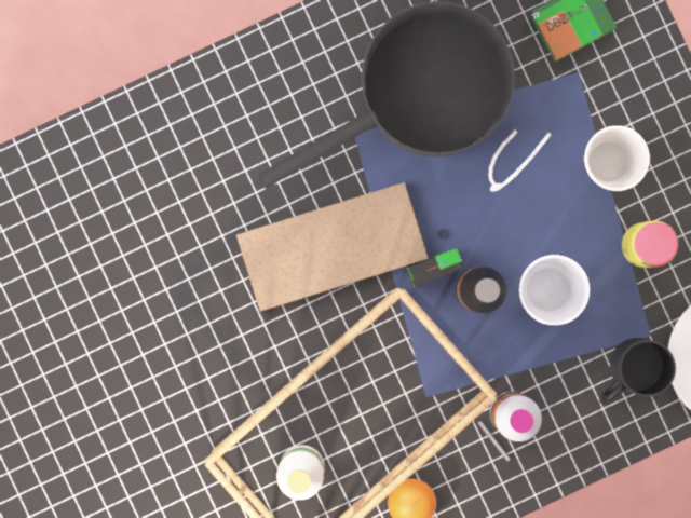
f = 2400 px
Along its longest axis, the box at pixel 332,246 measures 0.23m.
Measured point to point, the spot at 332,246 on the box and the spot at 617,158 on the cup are 0.4m apart.
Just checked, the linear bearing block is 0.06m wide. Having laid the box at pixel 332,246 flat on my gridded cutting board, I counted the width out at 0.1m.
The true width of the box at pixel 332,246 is 0.1m.
